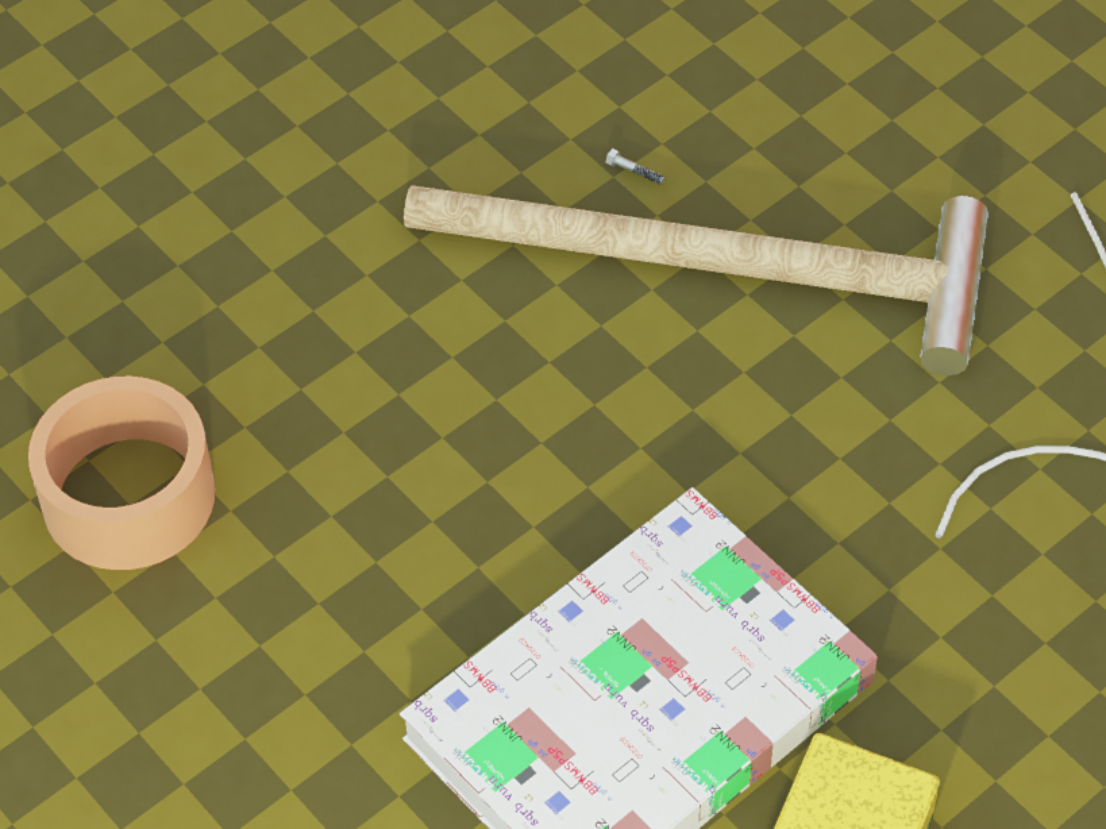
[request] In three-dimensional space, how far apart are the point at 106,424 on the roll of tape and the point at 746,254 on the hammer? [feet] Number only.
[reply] 1.2
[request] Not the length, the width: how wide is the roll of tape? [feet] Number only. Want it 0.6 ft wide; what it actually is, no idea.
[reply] 0.3
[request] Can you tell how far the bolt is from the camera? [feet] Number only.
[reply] 5.5
